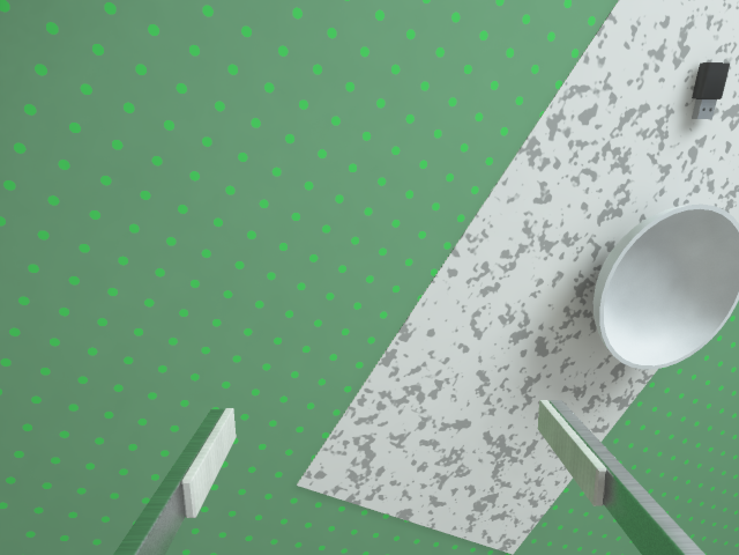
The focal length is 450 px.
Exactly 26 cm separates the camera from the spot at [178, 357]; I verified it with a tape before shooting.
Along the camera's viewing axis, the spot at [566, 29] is 25.3 cm out.
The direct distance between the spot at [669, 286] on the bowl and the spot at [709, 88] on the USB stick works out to 13.1 cm.
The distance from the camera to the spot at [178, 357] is 26 cm.
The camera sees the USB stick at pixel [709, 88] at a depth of 27.8 cm.
